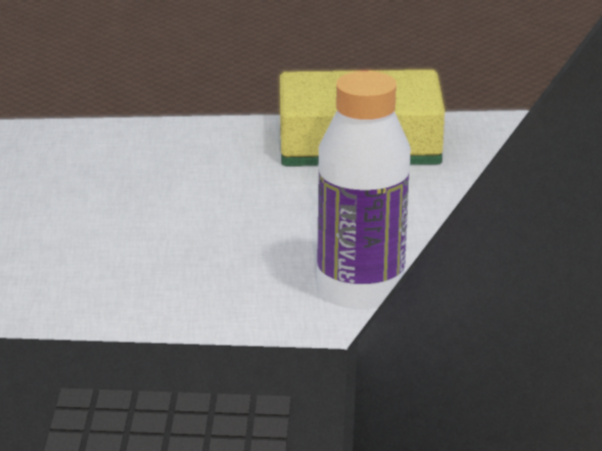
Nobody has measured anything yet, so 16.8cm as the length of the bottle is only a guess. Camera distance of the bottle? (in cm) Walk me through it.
Actual size: about 12.3 cm
Endpoints: (361, 308), (365, 72)
Apparent size = sqrt((365 - 361)^2 + (308 - 72)^2) = 236 px
Focal length: about 1980 px
Depth = focal length * actual size / apparent size = 1980 * 12.3 / 236 = 103.2 cm
